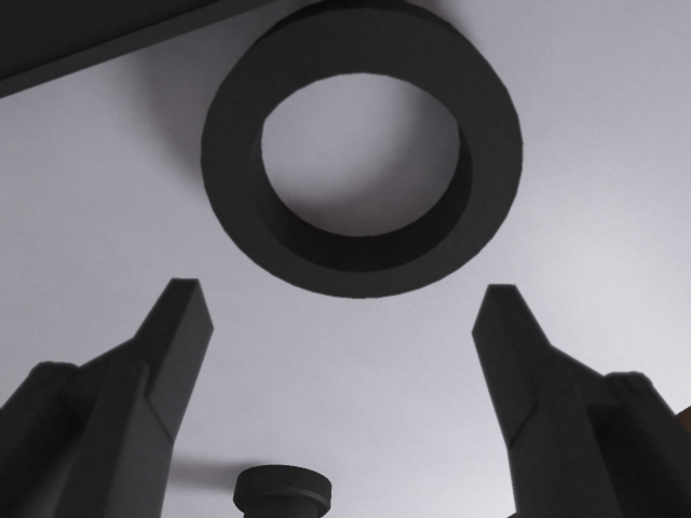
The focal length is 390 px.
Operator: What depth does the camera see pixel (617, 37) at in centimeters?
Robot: 12.3
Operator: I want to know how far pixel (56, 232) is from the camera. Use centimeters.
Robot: 18.2
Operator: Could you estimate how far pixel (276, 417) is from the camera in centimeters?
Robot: 29
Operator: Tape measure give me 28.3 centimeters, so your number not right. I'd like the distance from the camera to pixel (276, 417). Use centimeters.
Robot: 28.3
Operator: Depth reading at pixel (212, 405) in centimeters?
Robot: 27.5
